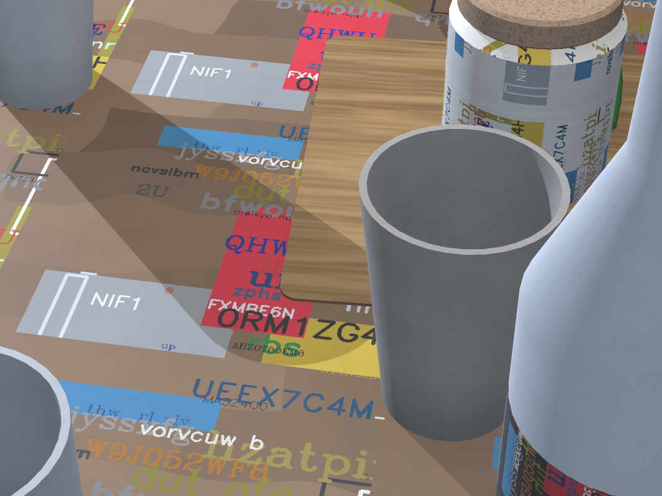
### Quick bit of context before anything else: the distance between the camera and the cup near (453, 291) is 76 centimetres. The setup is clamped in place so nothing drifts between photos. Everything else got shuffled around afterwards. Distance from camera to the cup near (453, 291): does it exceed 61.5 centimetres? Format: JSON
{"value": true}

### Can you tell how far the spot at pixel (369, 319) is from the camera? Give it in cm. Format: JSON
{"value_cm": 92.8}

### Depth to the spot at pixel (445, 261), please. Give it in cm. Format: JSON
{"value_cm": 74.5}

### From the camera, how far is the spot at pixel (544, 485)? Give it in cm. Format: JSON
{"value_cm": 57.6}

